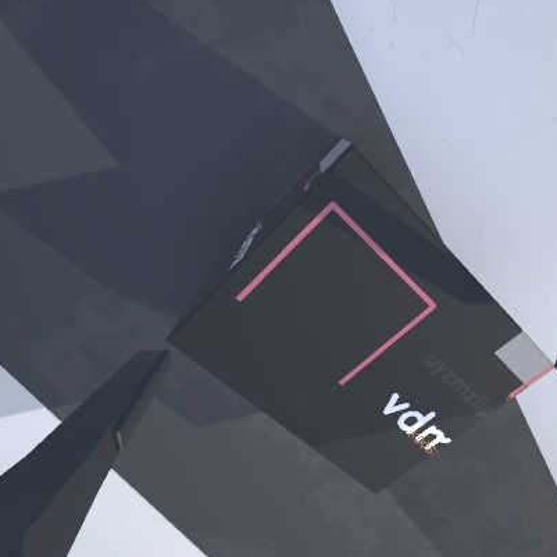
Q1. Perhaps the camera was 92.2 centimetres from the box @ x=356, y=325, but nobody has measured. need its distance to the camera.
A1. That's 11.8 centimetres.

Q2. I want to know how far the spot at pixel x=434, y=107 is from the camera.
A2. Looks like 15.5 centimetres.

